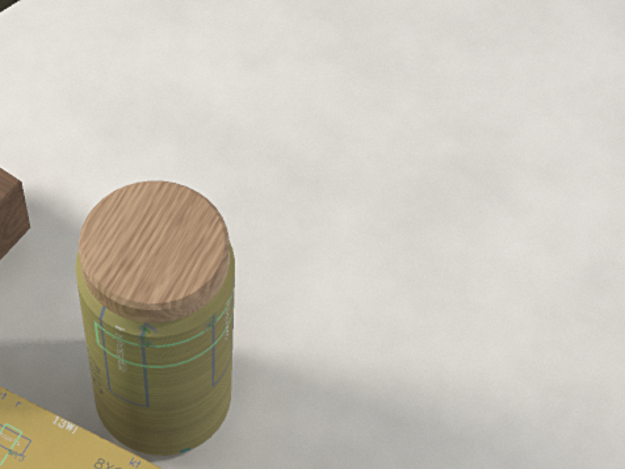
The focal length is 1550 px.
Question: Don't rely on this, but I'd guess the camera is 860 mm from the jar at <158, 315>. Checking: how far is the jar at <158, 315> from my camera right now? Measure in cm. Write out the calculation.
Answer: Physical size ≈ 6.4 cm
Endpoints: (83, 317), (233, 317)
Size in pixels = 233 - 83 = 150 px
Depth = focal length * physical size / size in pixels = 1550 * 6.4 / 150 = 66.1 cm
